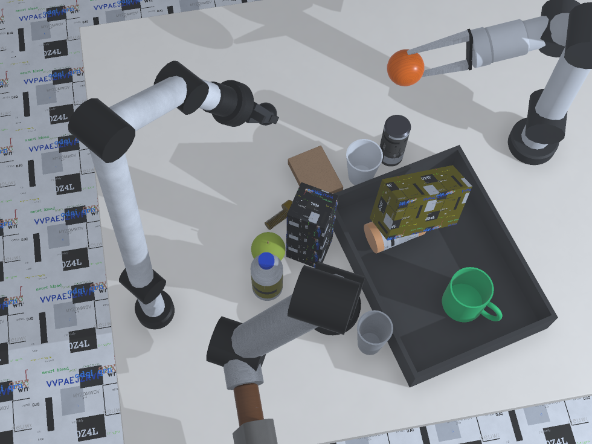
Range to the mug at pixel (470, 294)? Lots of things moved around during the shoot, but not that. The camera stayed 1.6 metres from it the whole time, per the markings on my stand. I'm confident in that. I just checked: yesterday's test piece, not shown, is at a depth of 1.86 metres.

1.6 metres.

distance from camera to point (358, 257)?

Roughly 1.56 metres.

